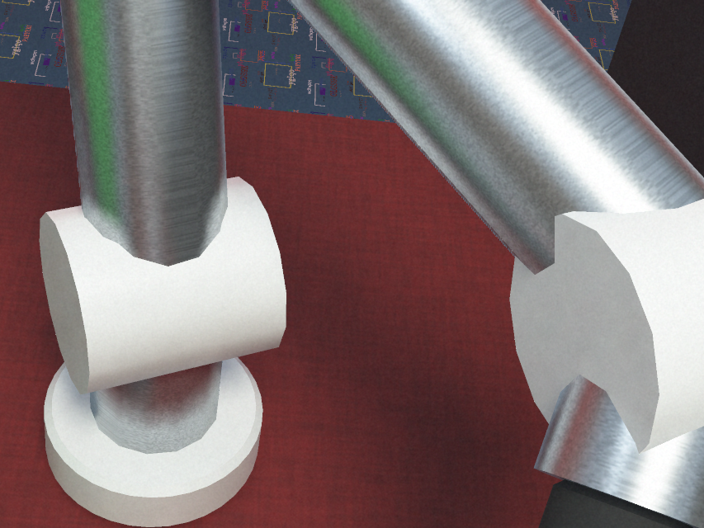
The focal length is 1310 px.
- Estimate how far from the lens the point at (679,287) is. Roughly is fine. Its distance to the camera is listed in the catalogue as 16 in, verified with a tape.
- 16 in.
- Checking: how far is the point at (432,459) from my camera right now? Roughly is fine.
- 29 in.
